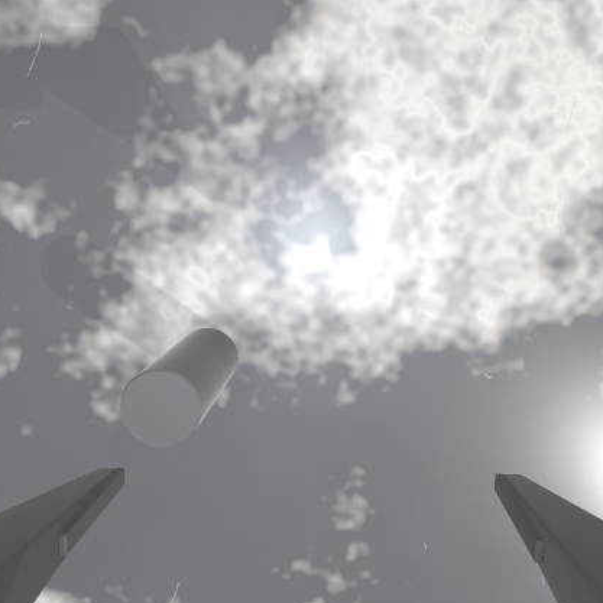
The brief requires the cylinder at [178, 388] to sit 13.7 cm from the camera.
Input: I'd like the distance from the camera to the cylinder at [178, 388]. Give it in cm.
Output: Roughly 15 centimetres from the viewpoint.
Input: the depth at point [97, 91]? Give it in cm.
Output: Maybe 19 centimetres.
